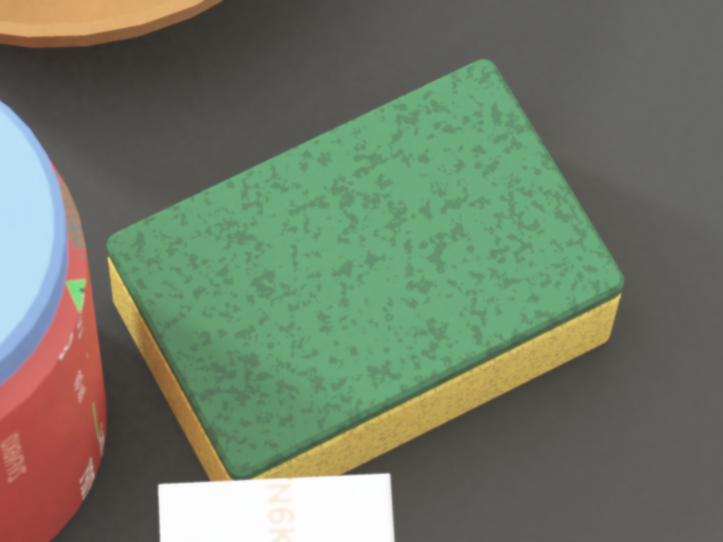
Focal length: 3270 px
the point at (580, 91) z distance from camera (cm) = 75.6
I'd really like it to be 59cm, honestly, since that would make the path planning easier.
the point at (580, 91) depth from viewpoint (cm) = 75.6
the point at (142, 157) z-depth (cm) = 74.7
